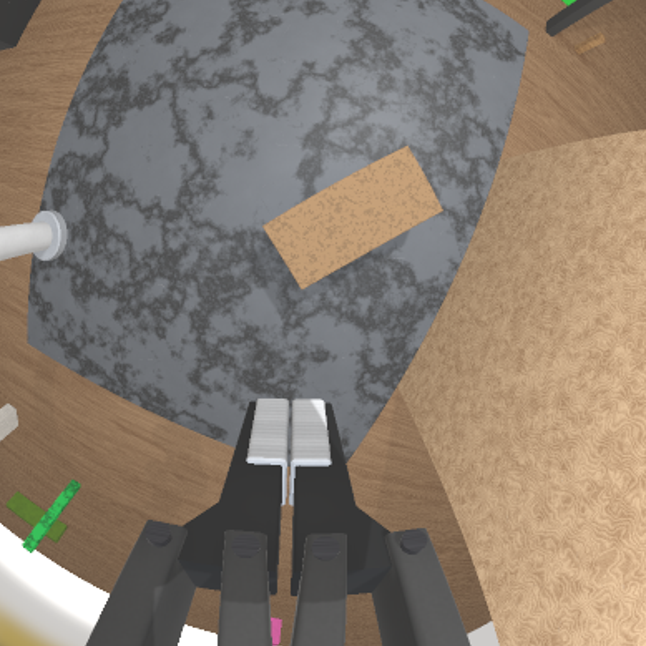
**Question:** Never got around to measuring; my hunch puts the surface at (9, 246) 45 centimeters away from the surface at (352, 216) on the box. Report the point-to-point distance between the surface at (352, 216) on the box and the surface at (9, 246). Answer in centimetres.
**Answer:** 46.3

